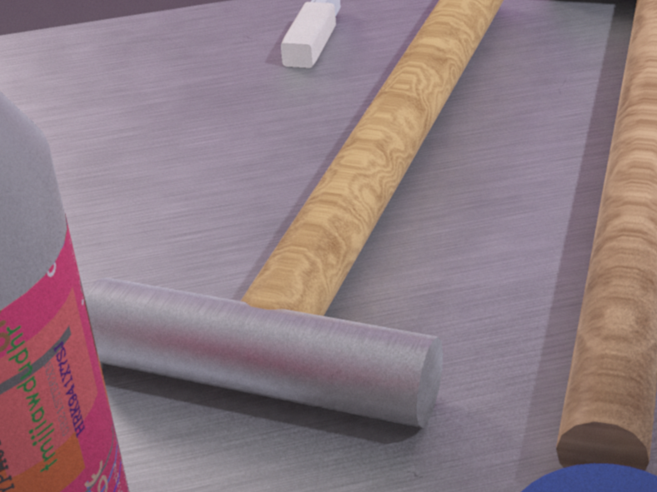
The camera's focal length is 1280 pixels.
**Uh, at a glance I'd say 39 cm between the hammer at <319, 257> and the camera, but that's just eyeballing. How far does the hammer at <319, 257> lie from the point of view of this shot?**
40.9 cm

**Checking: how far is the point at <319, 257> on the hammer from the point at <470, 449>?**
8.2 cm

